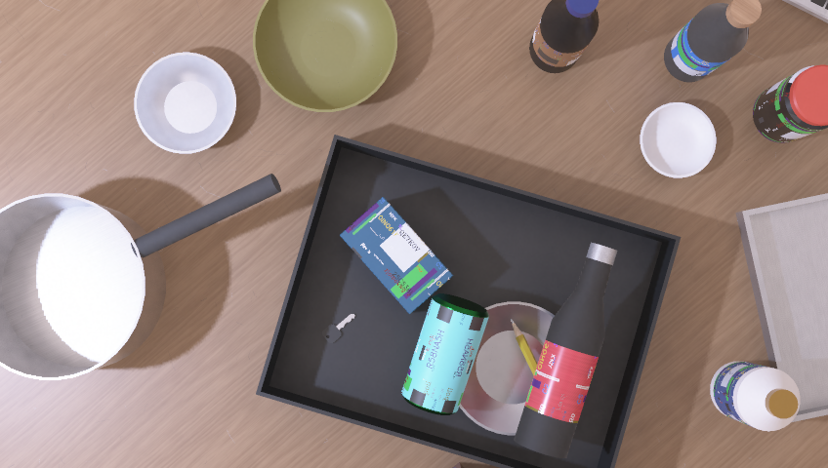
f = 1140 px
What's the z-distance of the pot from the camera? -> about 52.1 inches
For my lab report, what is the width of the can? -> about 2.5 inches
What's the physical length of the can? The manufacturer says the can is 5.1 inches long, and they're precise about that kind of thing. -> 5.1 inches
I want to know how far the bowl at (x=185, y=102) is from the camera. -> about 52.4 inches
